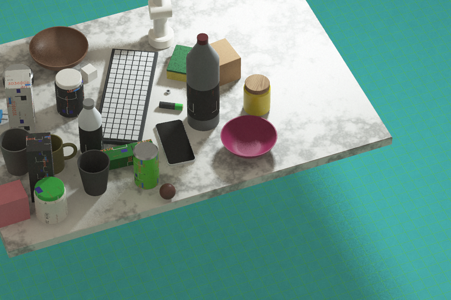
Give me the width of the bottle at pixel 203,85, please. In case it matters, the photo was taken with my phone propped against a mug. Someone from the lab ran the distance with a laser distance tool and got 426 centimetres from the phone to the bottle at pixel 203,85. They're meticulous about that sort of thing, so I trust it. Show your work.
Distance = 426.0 cm (your figure)
Opposite edges: (186, 82), (219, 82)
Size in pixels = 219 - 186 = 33 px
Focal length ≈ 1900 px
Real size = distance × size in pixels / focal length = 426.0 × 33 / 1900 = 7.4 cm
